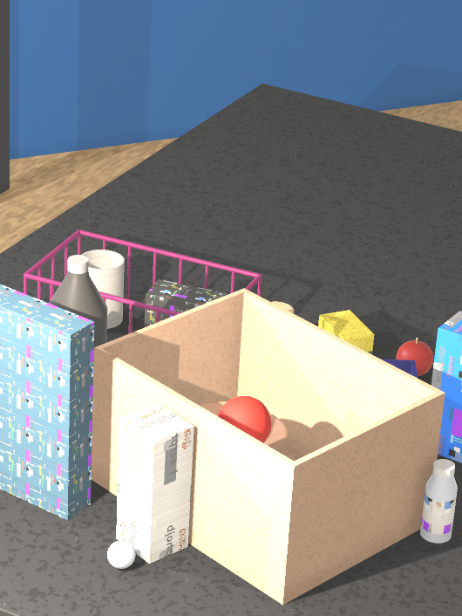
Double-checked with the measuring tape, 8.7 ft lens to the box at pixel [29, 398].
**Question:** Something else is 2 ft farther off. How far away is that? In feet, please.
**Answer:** 10.7 ft

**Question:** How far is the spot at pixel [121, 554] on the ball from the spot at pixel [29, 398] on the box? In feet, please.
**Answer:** about 0.8 ft

